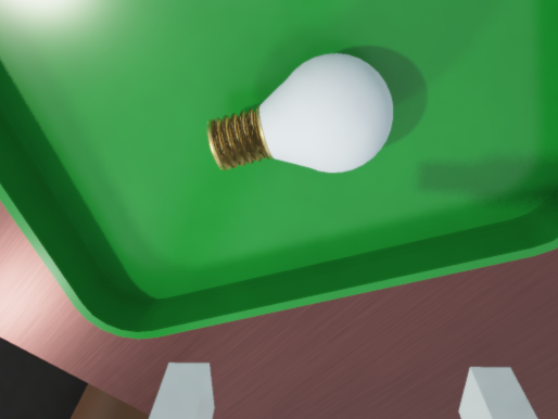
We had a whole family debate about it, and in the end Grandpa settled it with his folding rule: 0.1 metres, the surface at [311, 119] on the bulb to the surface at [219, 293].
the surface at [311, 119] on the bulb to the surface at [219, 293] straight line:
0.1 metres.
